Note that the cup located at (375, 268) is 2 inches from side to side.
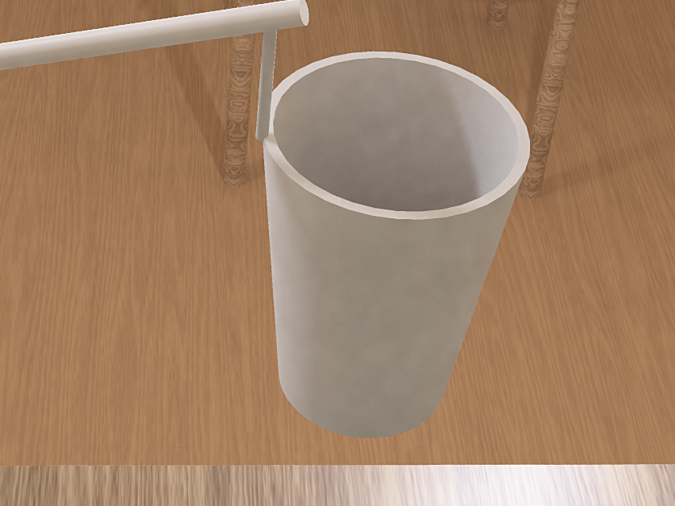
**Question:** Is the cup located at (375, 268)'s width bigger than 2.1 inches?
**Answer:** no

